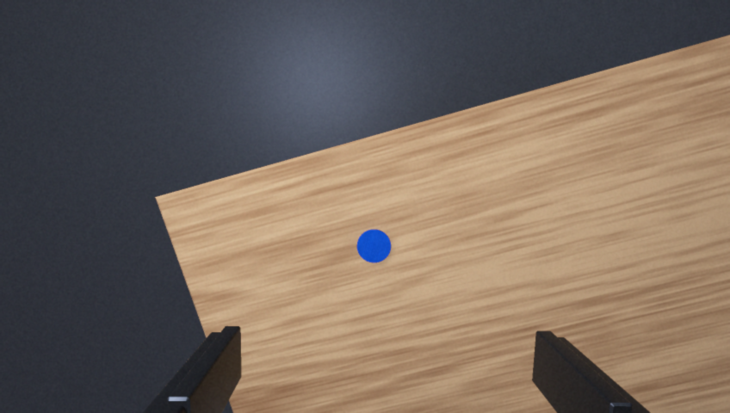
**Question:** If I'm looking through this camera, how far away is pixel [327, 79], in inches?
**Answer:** 33.3 inches

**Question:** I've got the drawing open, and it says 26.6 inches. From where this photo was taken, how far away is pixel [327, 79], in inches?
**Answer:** 26.6 inches

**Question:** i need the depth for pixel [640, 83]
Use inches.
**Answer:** 8.1 inches

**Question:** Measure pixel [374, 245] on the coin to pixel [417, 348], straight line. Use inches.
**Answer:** 2.7 inches

